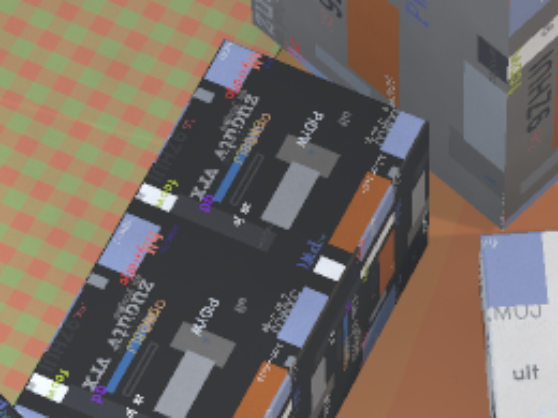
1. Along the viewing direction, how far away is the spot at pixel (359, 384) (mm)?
About 1235mm.
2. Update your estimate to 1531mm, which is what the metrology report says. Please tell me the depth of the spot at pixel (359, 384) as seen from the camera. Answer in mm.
1531mm.
